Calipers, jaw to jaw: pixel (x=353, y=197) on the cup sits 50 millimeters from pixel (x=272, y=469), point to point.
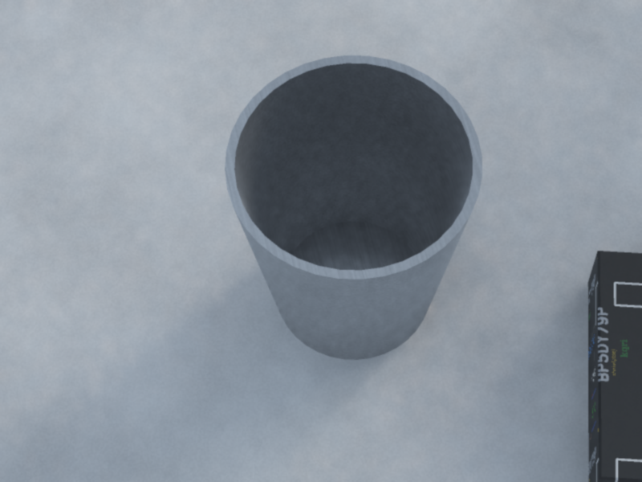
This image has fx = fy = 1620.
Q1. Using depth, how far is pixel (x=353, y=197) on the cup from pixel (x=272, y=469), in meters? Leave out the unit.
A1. 0.05

